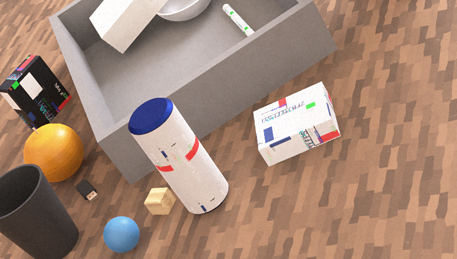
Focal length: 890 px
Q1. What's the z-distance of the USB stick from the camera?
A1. 109.5 centimeters.

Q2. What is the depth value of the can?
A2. 91.3 centimeters.

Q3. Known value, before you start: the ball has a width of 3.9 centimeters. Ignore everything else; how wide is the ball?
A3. 3.9 centimeters.

